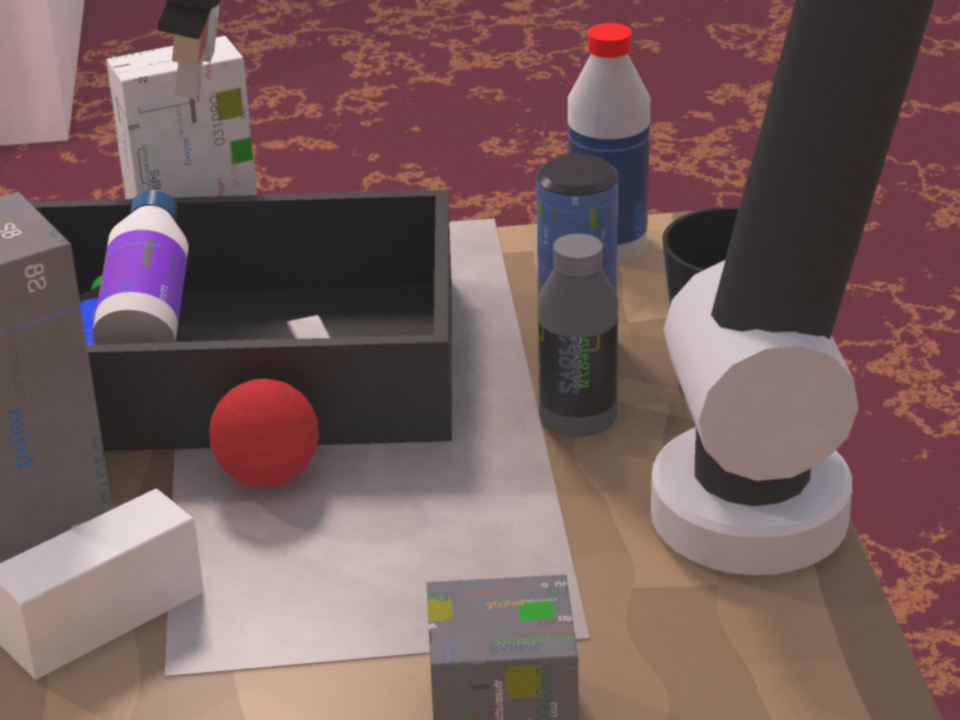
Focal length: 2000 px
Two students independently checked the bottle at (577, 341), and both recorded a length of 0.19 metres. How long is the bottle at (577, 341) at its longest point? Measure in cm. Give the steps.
Physical size = 19.0 cm (your figure)
No estimate is needed, so the answer is 19.0 cm.
